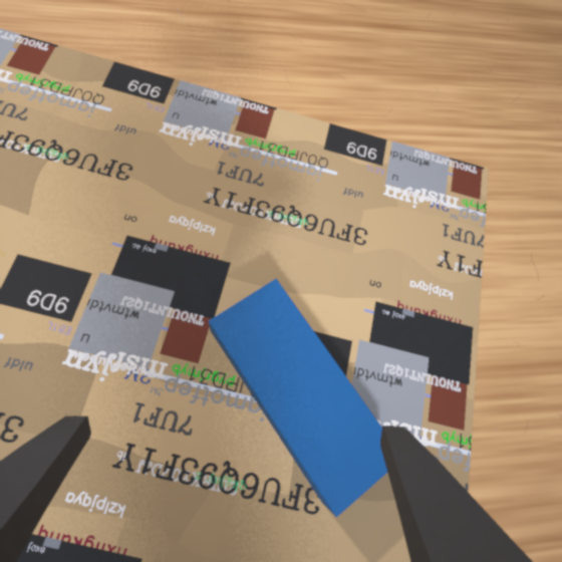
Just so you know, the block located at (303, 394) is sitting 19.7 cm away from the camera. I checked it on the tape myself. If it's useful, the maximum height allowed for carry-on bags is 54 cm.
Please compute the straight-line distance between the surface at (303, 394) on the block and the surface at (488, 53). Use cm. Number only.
33.1
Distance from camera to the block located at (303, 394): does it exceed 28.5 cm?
No.
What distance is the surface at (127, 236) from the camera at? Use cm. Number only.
24.3
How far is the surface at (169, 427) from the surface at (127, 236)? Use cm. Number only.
11.6
